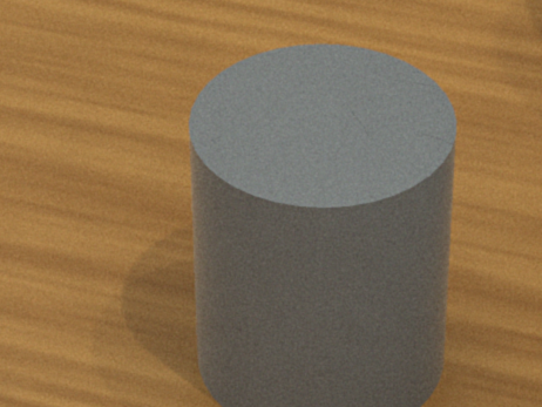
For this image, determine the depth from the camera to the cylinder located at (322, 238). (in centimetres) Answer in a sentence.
The distance from the camera to the cylinder located at (322, 238) is 47.6 centimeters.

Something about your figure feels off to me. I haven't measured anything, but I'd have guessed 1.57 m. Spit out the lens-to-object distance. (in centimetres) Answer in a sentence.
The cylinder located at (322, 238) sits 47.6 centimeters from the camera.

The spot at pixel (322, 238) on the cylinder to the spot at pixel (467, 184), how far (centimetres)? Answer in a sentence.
A straight line from the spot at pixel (322, 238) on the cylinder to the spot at pixel (467, 184) would be 11.6 centimeters long.

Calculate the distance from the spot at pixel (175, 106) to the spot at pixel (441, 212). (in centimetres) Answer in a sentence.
Going straight from the spot at pixel (175, 106) to the spot at pixel (441, 212) covers 13.8 centimeters.

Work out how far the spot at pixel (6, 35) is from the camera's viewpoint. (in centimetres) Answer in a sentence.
The distance from the camera to the spot at pixel (6, 35) is 63.7 centimeters.

